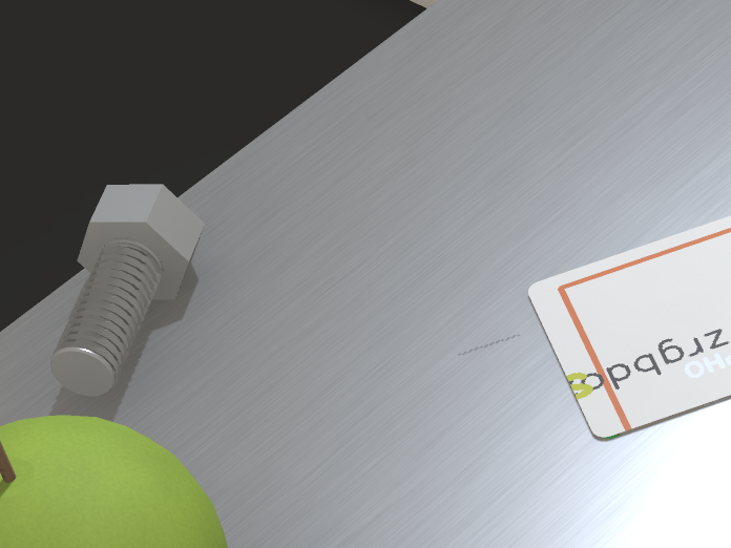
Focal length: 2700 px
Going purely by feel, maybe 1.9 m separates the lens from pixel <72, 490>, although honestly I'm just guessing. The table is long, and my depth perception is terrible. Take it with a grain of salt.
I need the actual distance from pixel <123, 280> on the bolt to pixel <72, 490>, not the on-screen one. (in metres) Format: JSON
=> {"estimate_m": 0.12}
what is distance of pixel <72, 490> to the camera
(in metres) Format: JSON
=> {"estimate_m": 0.51}
